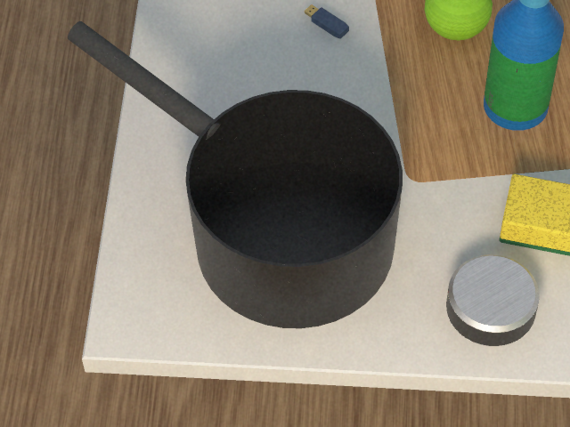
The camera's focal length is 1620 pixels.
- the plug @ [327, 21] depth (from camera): 1.73 m
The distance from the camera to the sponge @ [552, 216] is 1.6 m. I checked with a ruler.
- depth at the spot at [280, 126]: 1.63 m
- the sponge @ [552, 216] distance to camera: 1.6 m
